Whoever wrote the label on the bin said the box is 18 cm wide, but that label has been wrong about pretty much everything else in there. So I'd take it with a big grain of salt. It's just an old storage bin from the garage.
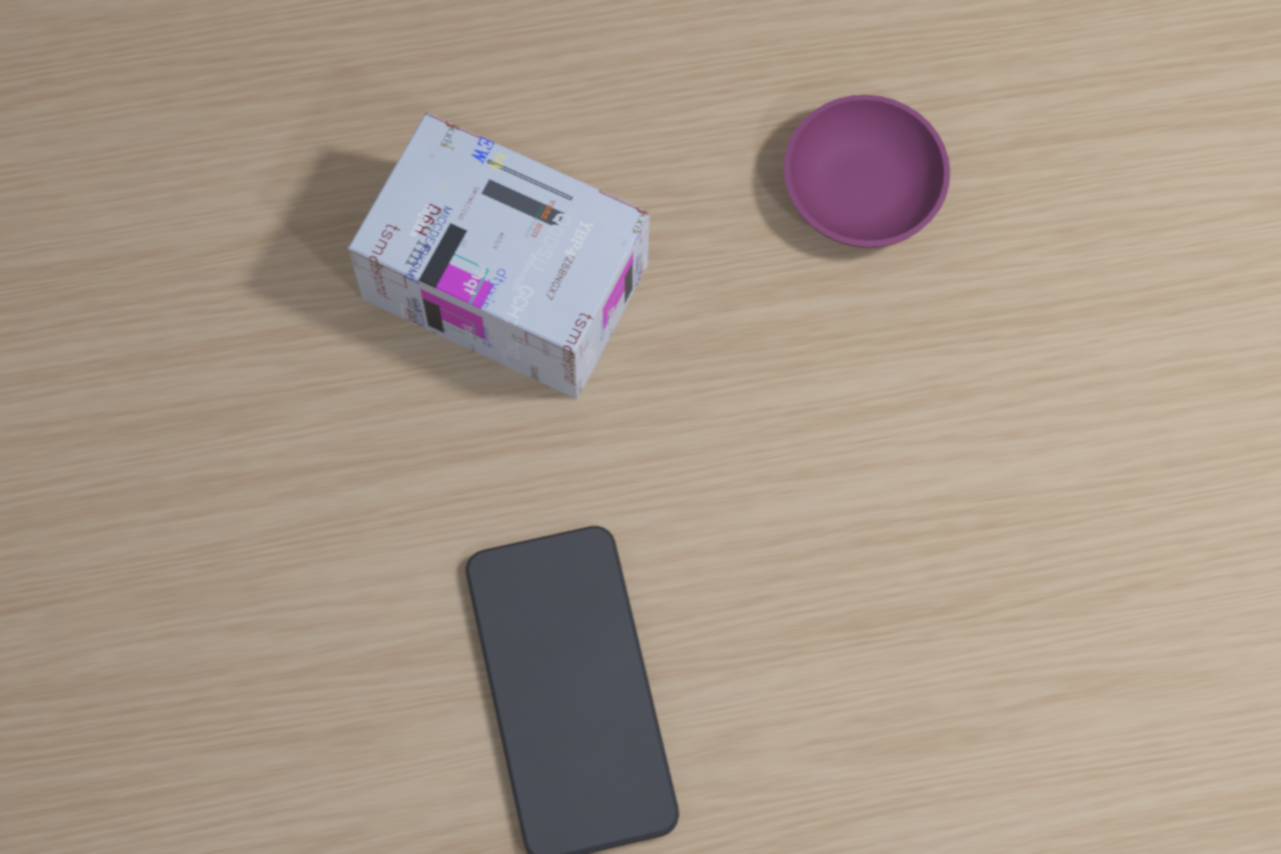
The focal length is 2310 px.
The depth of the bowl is 115.4 cm.
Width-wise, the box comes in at 13 cm.
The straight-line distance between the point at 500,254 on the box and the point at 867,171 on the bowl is 20.2 cm.
